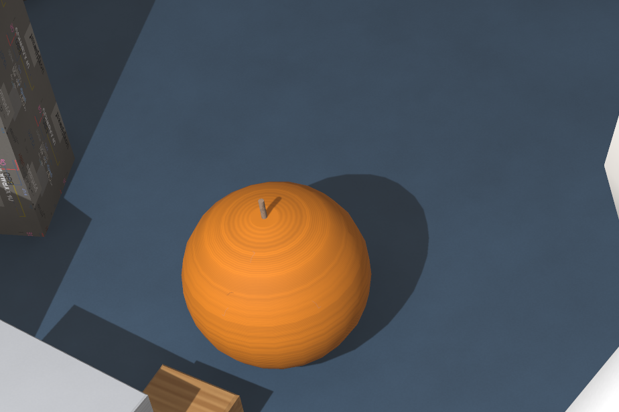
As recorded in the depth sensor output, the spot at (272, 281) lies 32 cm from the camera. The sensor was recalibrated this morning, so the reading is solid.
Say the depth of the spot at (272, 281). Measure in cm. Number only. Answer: 32
